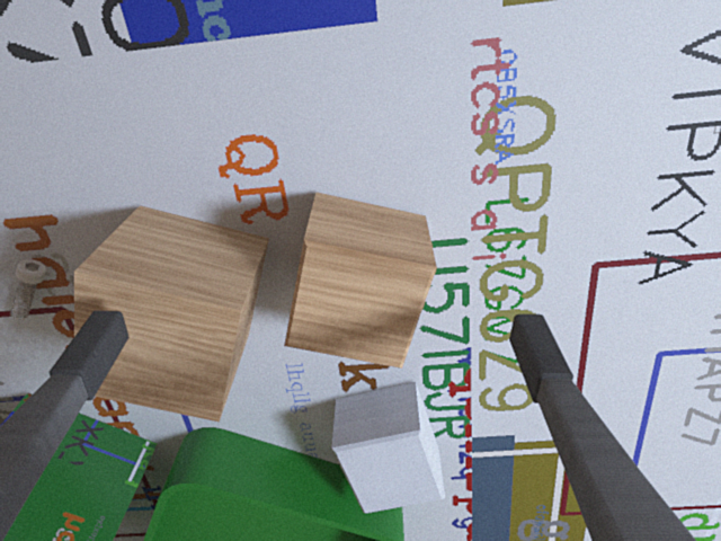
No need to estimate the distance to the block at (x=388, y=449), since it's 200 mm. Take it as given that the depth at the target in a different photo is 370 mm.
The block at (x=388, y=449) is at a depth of 200 mm.
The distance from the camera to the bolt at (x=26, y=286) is 192 mm.
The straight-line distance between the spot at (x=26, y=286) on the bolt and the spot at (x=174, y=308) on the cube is 84 mm.
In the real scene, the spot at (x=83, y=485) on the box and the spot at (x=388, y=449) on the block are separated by 125 mm, point to point.
